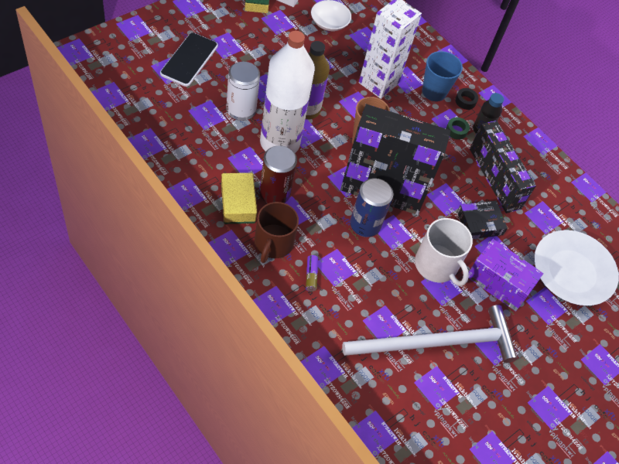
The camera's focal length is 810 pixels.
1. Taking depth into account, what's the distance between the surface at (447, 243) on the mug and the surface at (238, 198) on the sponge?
Roughly 0.43 m
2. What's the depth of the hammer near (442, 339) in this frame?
Roughly 1.53 m
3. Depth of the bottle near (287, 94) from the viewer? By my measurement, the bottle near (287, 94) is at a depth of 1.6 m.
1.6 m
